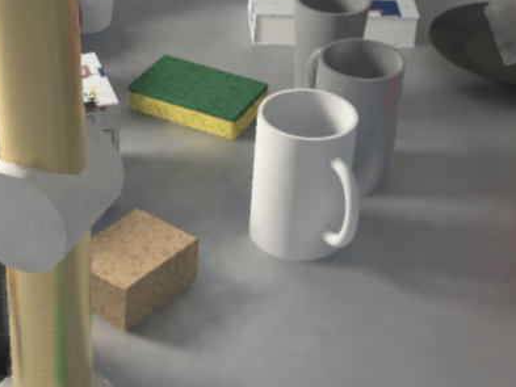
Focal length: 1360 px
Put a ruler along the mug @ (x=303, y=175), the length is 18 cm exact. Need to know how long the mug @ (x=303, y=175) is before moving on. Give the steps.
True size = 18.0 cm (your figure)
There's nothing to calculate: the length is 18.0 cm.
